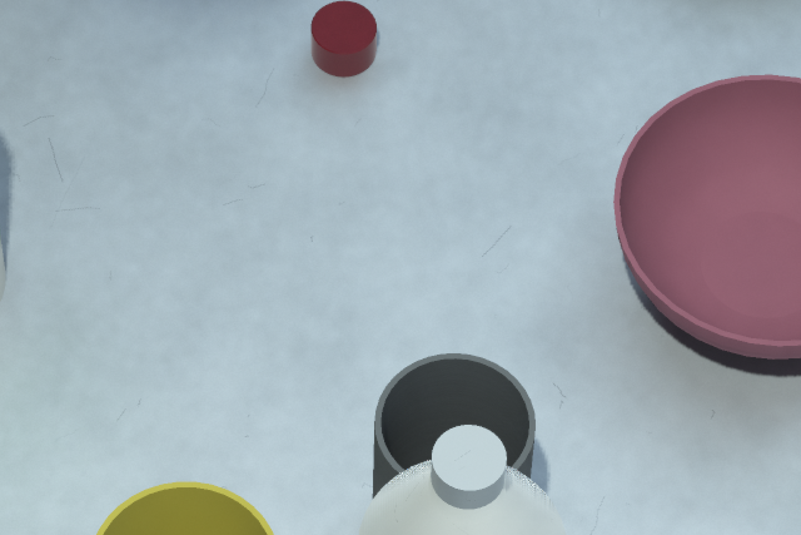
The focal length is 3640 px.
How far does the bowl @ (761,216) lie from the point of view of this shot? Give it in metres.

1.88

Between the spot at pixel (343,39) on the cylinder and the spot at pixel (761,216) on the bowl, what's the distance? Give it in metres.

0.24

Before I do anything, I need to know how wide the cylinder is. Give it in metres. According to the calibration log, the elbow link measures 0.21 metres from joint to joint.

0.03

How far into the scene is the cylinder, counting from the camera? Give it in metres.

1.91

